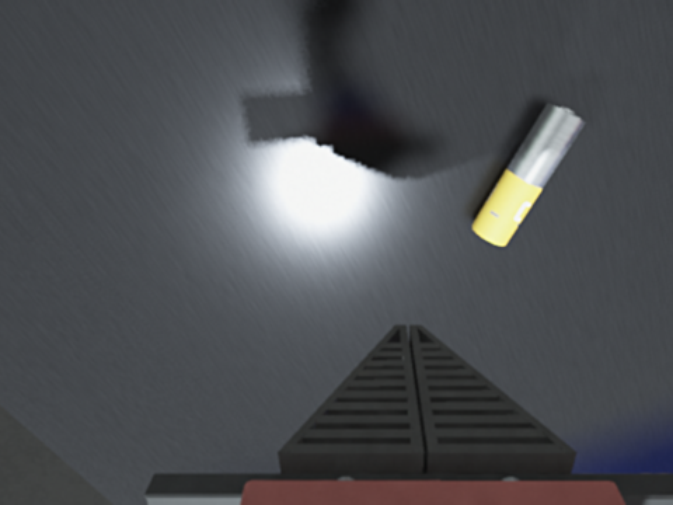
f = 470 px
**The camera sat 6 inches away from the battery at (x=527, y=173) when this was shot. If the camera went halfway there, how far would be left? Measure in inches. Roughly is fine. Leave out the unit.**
3

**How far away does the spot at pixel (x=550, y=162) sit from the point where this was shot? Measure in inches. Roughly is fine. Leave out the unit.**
6

